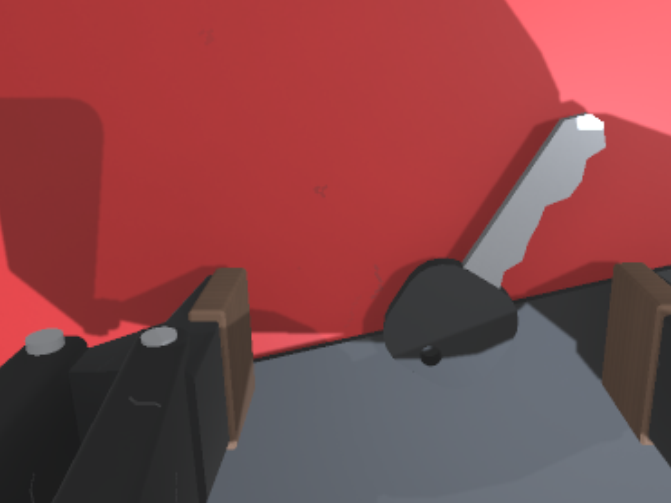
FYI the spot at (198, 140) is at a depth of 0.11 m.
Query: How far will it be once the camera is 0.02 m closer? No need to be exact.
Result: That would be 0.09 m.
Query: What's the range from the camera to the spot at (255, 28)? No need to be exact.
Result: That's 0.1 m.
